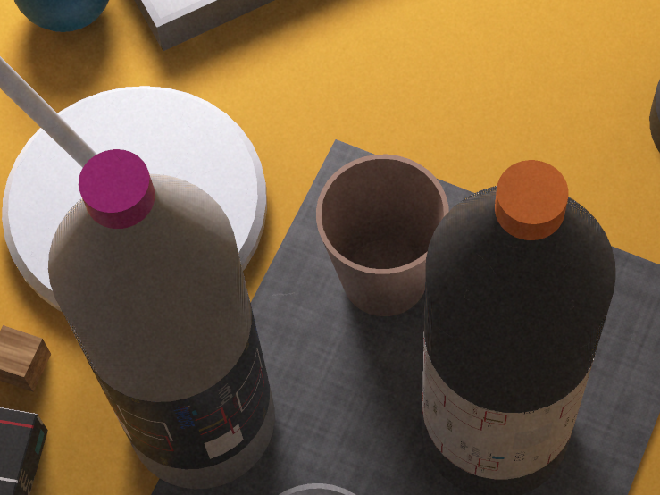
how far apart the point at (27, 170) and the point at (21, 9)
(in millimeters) 111 millimeters
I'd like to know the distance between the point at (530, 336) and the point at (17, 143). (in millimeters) 458 millimeters
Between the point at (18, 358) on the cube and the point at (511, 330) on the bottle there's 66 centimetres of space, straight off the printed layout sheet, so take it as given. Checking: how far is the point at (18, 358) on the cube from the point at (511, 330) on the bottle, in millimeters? 660 millimeters
